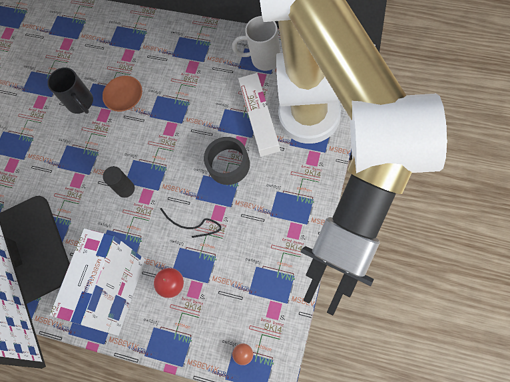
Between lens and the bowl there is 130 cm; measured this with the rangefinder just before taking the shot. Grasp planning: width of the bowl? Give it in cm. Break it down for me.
Depth ≈ 130.0 cm (as stated)
Opposite edges: (102, 93), (141, 93)
Size in pixels = 141 - 102 = 39 px
Focal length ≈ 570 px
True size = depth · size in pixels / focal length = 130.0 · 39 / 570 = 8.9 cm
